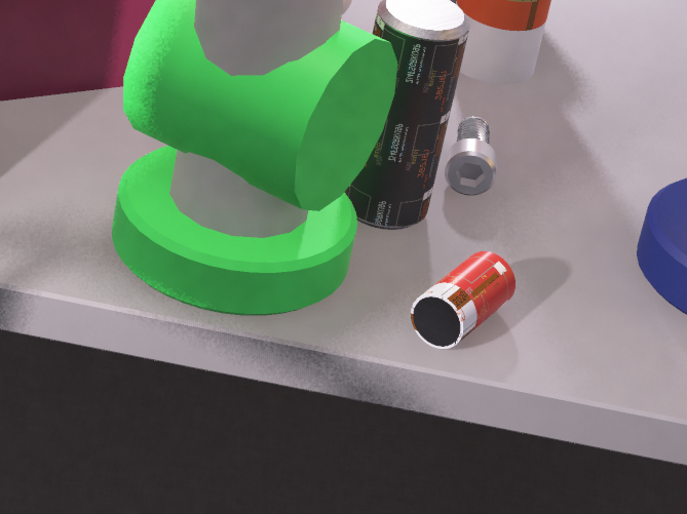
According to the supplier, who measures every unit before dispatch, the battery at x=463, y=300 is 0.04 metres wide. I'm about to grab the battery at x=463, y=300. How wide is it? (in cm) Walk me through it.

Actual size ≈ 4.0 cm (given)
Answer: 4.0 cm
